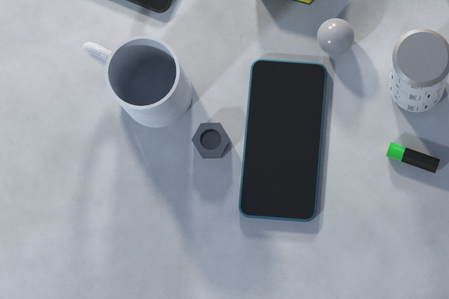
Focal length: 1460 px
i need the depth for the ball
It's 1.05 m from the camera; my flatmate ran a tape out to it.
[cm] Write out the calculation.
Distance from the camera ≈ 105.0 cm, as given
Answer: 105.0 cm
